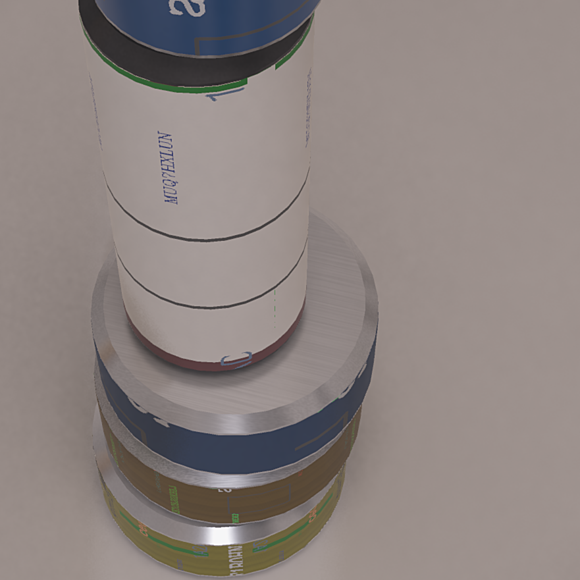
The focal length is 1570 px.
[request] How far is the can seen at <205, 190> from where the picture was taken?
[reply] 370 millimetres
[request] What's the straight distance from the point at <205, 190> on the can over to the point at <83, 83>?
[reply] 284 millimetres
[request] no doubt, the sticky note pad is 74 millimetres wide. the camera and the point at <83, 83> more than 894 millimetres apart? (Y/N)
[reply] N
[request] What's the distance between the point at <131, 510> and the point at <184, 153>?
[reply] 181 millimetres
